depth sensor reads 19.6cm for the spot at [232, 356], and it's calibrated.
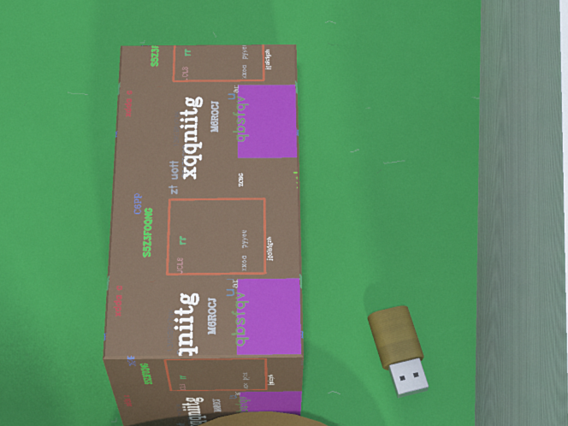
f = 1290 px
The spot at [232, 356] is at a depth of 19.6cm.
